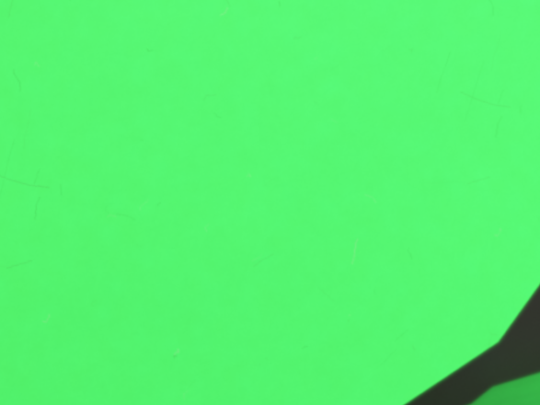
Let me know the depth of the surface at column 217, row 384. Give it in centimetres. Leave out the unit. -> 27.9
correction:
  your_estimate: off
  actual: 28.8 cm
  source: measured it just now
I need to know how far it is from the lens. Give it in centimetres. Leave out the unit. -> 28.8
